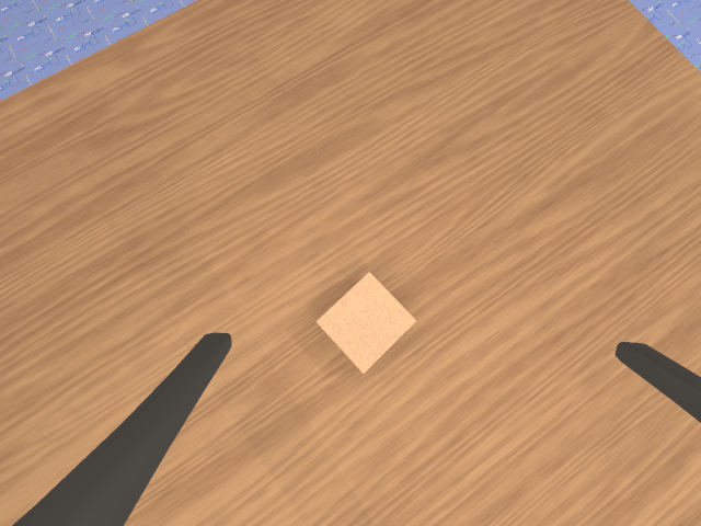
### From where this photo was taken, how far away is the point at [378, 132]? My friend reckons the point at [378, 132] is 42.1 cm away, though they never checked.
43.7 cm

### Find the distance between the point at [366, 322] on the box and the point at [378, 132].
24.9 cm

